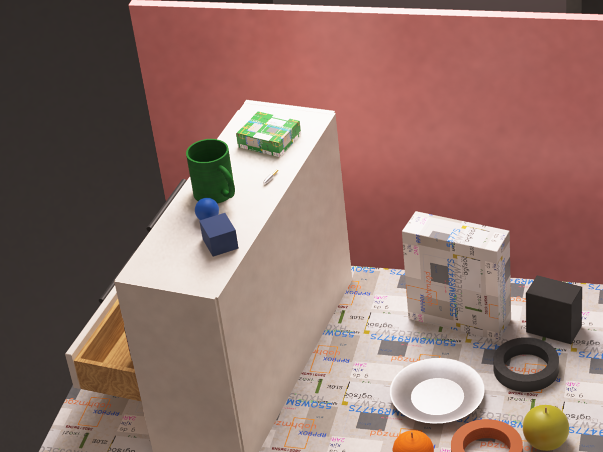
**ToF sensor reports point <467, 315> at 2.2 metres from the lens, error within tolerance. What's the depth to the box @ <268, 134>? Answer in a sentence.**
The box @ <268, 134> sits 2.09 metres from the camera.

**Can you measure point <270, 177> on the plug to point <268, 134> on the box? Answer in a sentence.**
The distance from point <270, 177> on the plug to point <268, 134> on the box is 0.08 metres.

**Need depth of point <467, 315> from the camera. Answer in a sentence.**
The z-distance from the camera to point <467, 315> is 2.2 metres.

